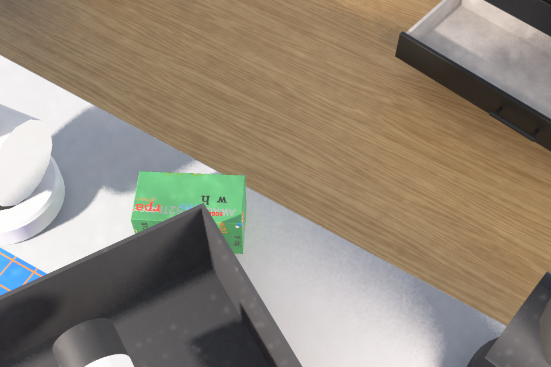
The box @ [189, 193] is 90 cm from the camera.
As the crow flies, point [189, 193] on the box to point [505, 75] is 133 cm.
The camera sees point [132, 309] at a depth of 89 cm.
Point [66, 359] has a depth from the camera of 72 cm.
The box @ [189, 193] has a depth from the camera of 90 cm.
